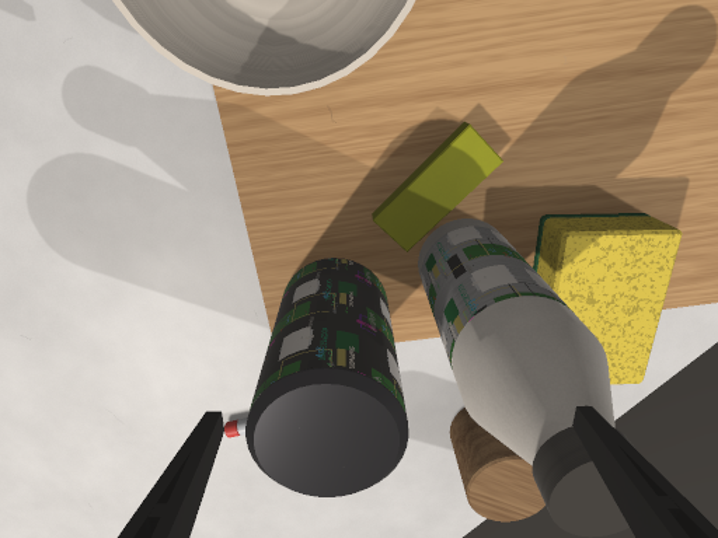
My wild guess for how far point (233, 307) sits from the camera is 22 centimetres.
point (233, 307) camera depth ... 30.1 centimetres.
